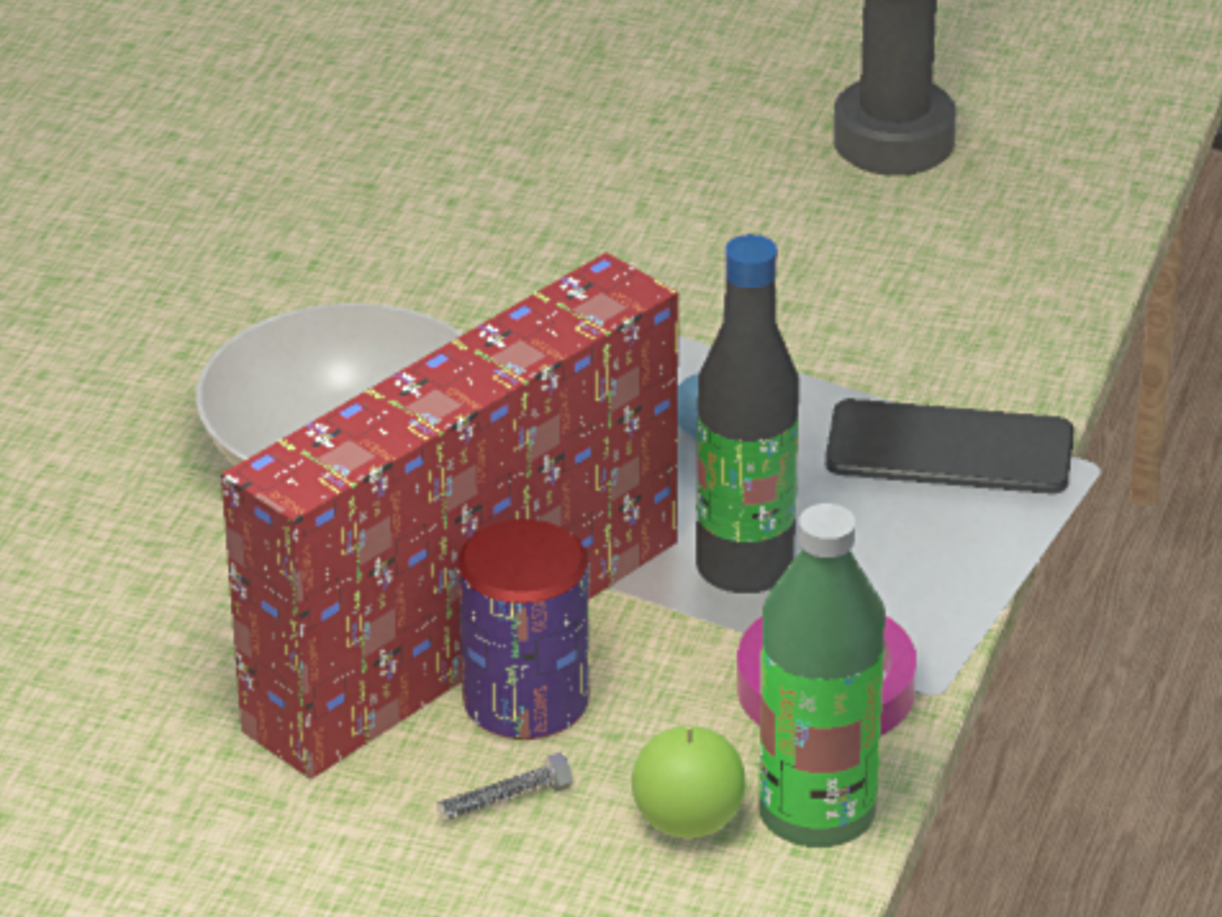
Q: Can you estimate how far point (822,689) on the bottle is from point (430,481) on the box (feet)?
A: 0.8 feet
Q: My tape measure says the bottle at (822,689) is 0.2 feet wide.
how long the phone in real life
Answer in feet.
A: 0.5 feet
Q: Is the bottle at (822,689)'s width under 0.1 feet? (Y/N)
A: N
